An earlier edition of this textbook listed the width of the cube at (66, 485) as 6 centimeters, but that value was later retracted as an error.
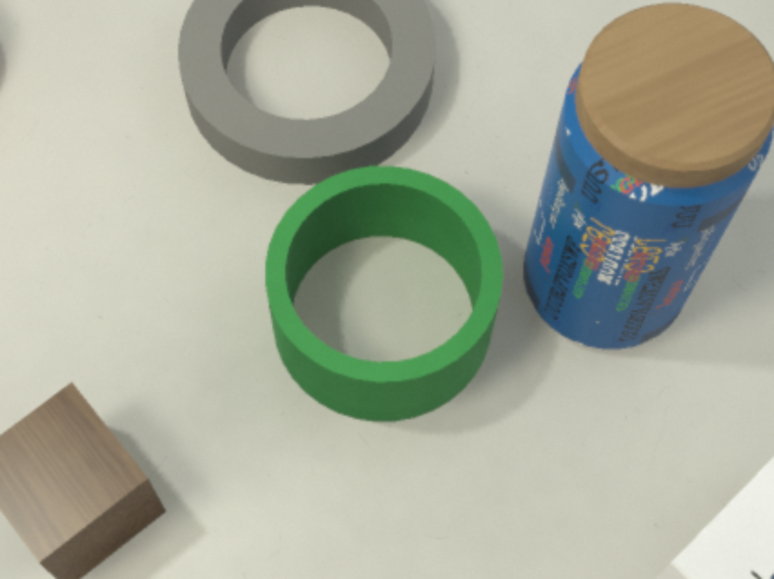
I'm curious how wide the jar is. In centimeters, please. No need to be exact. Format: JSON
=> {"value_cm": 7}
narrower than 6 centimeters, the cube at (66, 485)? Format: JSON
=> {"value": true}
